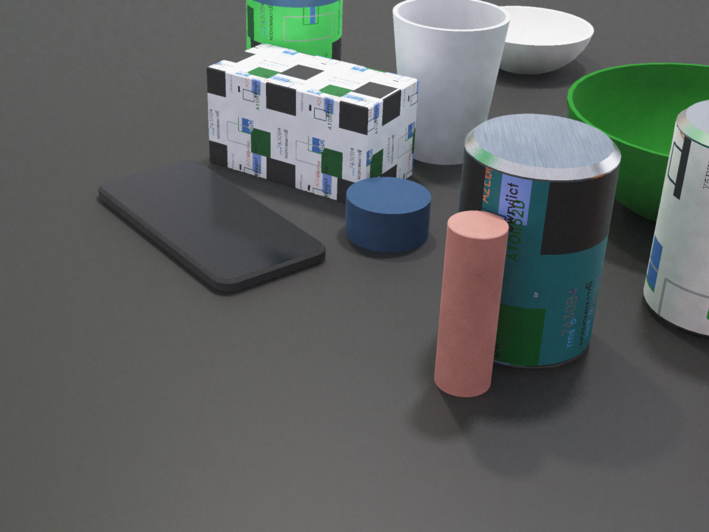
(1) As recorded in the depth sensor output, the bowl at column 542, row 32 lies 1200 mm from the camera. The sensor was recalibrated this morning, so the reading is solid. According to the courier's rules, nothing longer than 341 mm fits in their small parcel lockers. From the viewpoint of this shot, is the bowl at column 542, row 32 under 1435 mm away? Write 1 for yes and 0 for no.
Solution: 1
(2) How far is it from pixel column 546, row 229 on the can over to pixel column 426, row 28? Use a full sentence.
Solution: Going straight from pixel column 546, row 229 on the can to pixel column 426, row 28 covers 306 mm.
